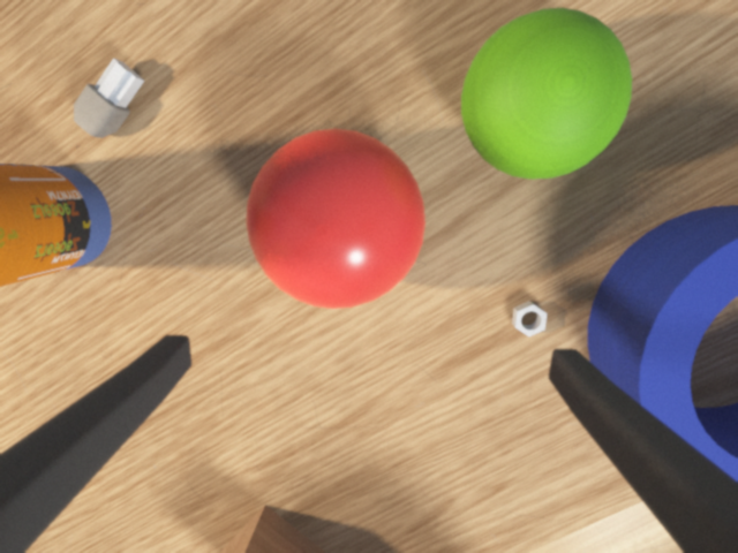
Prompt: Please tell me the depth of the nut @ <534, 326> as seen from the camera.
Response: About 8.2 inches.

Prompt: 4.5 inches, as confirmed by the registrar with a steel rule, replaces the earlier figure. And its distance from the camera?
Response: 4.5 inches.

